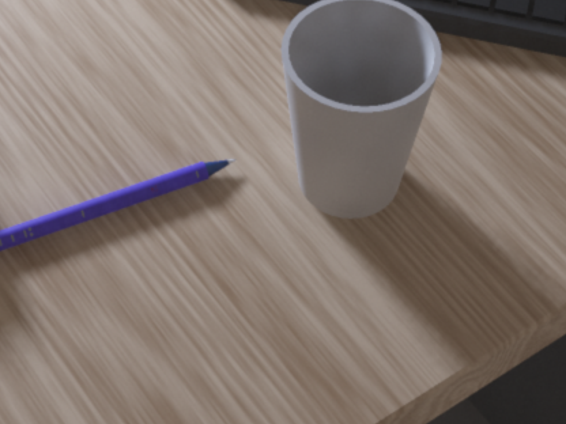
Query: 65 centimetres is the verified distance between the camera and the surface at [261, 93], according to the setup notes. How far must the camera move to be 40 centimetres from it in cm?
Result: 25 centimetres
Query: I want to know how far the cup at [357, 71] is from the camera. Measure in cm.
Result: ~60.1 centimetres
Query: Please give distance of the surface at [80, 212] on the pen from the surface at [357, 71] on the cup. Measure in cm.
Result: ~13.3 centimetres
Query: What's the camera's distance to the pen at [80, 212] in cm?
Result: ~59.7 centimetres
